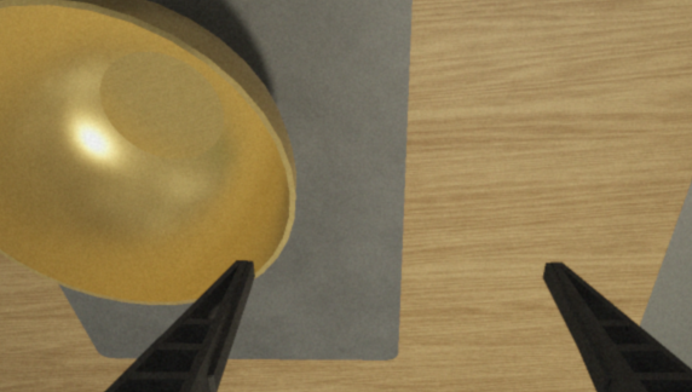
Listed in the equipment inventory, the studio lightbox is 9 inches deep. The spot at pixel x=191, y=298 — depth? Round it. Around 13 inches
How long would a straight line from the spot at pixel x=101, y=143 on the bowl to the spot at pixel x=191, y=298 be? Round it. Around 5 inches
